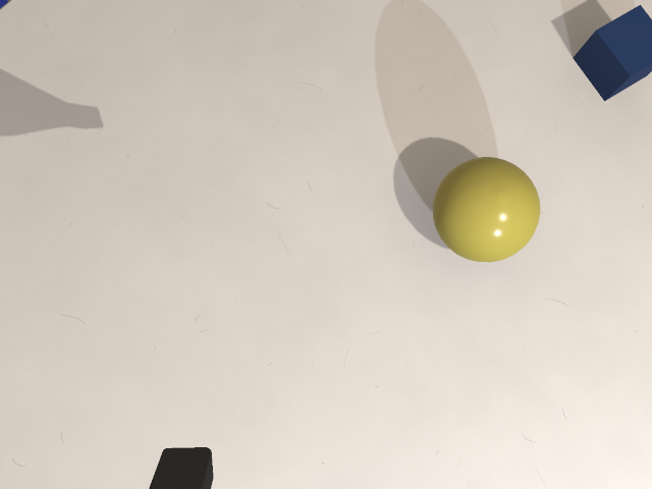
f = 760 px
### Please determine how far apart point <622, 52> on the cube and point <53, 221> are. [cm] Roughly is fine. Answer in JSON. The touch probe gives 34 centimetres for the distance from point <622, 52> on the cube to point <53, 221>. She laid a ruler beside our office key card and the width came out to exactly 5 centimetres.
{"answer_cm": 34}

